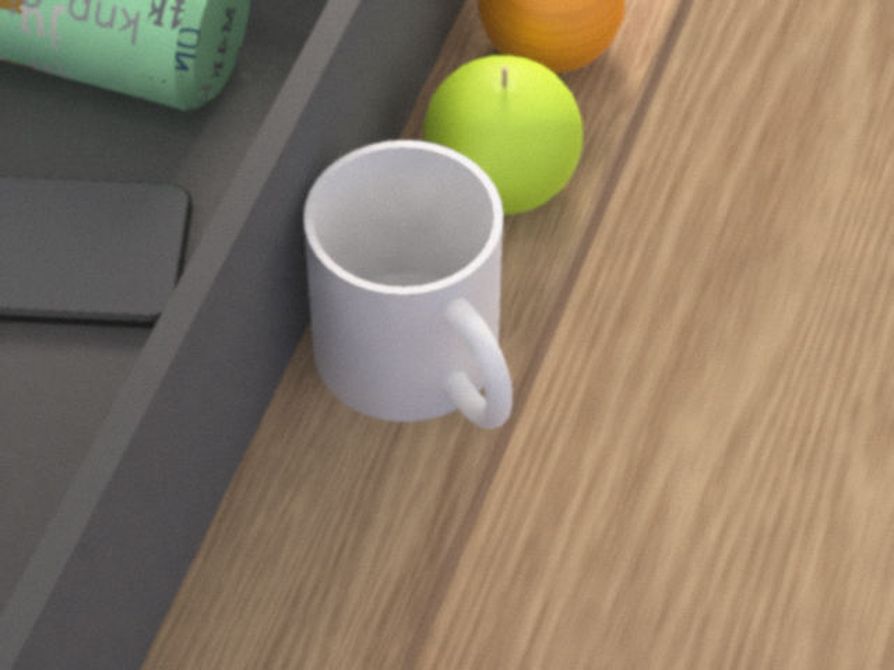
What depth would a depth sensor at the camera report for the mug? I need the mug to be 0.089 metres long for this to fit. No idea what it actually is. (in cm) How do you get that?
True size: about 11.0 cm
Opposite edges: (399, 141), (414, 421)
Size in pixels = sqrt((414 - 399)^2 + (421 - 141)^2) = 280 px
Focal length: about 2450 px
Distance from the camera = focal length * true size / size in pixels = 2450 * 11.0 / 280 = 96.2 cm
